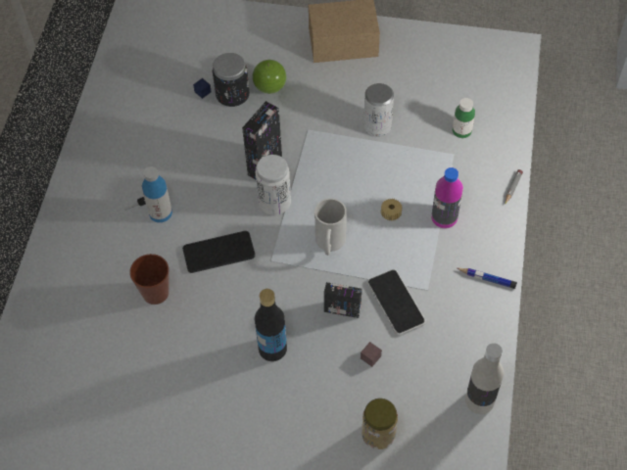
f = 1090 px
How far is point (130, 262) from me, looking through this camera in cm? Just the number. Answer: 239
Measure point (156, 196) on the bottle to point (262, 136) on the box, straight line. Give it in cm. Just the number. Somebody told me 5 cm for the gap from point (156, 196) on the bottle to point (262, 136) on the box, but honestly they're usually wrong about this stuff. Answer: 26
